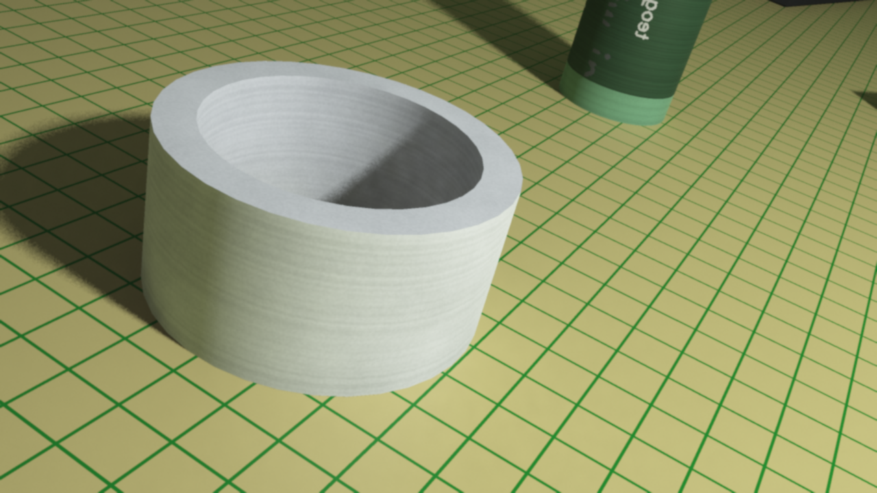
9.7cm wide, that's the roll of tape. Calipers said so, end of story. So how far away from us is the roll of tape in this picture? ~19.9cm.
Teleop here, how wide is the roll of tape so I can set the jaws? 9.7cm.
